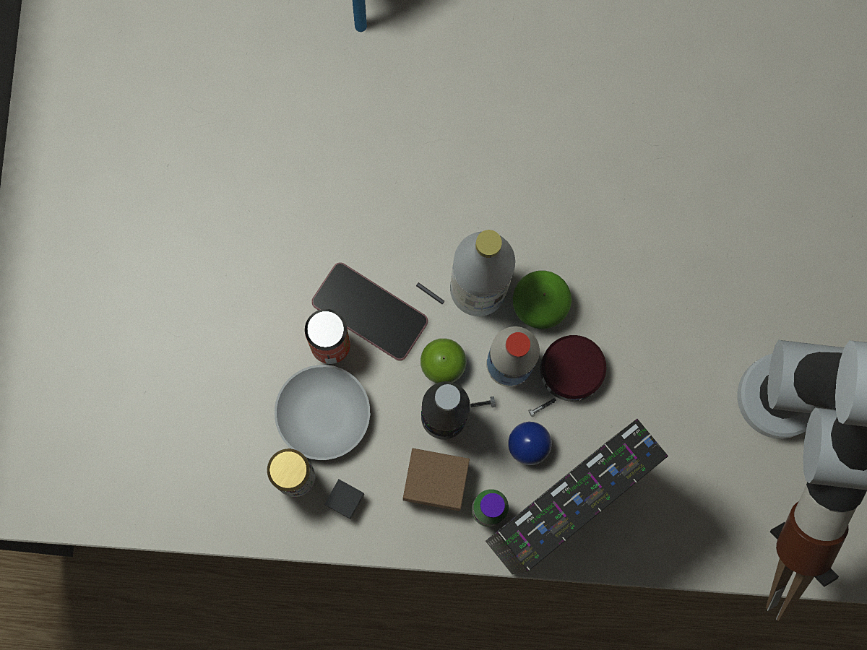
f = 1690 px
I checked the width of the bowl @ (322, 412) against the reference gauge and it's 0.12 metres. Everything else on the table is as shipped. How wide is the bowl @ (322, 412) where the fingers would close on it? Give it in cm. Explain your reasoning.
True size: about 12.0 cm, as given
Answer: 12.0 cm
